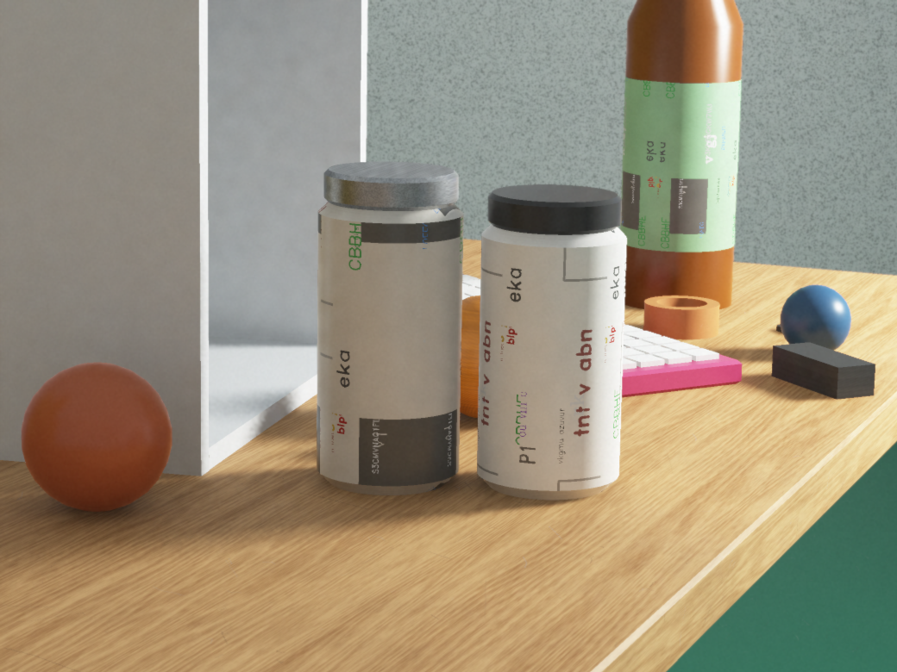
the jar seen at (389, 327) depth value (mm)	1117
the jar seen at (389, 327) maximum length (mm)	154
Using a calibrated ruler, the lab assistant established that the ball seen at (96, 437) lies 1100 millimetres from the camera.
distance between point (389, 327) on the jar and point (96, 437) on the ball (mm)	148
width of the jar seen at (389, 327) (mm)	68
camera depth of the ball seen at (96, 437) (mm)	1100
